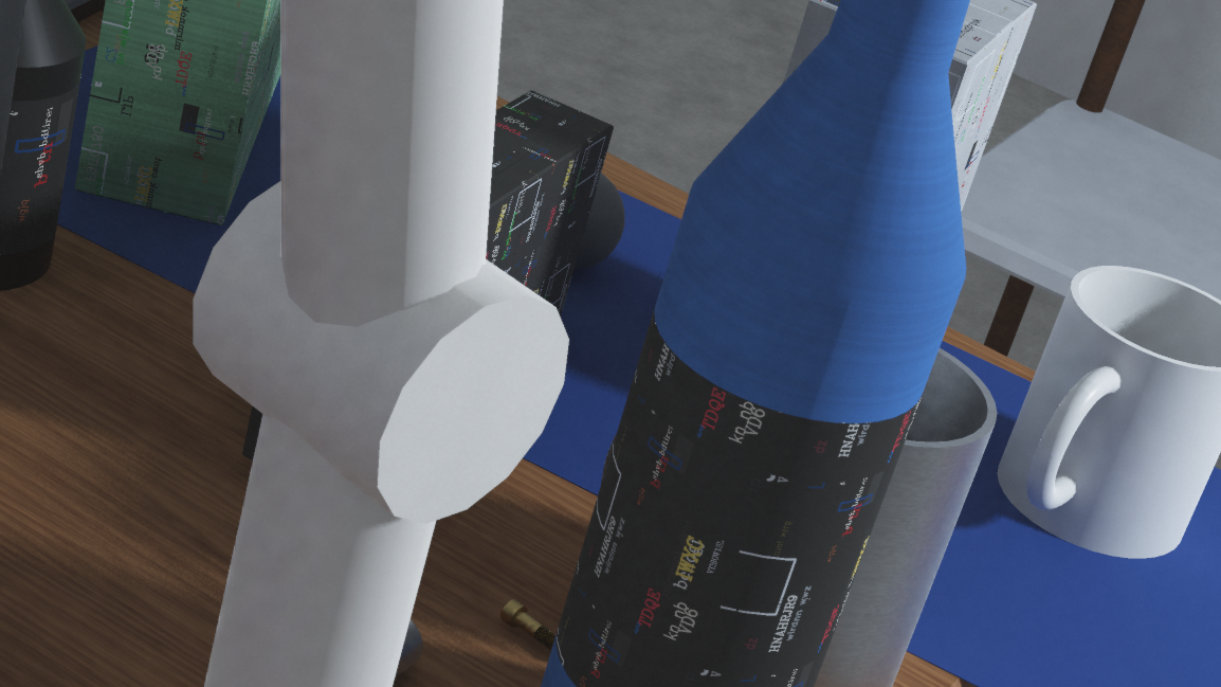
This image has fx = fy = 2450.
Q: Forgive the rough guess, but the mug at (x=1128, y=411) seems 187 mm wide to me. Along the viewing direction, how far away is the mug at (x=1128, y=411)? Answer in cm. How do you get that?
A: Actual size ≈ 7.4 cm
Opposite edges: (1034, 375), (1220, 450)
Size in the image = √((1220 - 1034)² + (450 - 375)²) = 201 px
Depth = focal length · actual size / size in the image = 2450 · 7.4 / 201 = 90.2 cm
